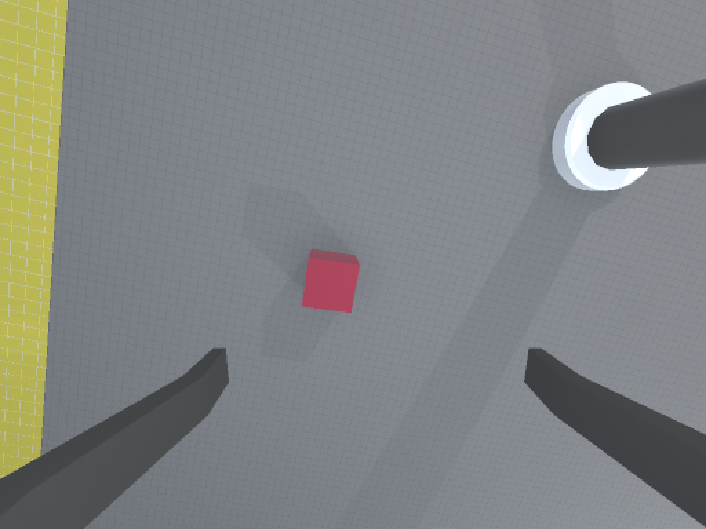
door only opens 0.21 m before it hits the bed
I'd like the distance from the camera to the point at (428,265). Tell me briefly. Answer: About 0.319 m.
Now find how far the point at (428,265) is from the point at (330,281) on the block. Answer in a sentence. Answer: They're about 0.104 m apart.
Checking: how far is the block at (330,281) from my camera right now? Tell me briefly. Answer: 0.272 m.
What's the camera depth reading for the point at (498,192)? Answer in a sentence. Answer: It's 0.308 m away.
